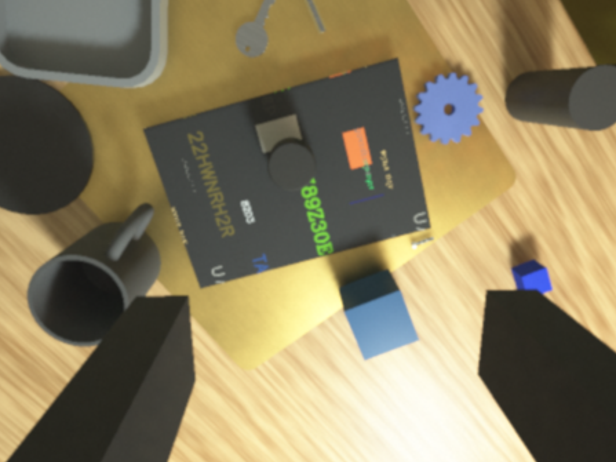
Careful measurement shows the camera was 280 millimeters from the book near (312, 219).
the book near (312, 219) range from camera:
280 millimeters
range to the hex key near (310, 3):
253 millimeters
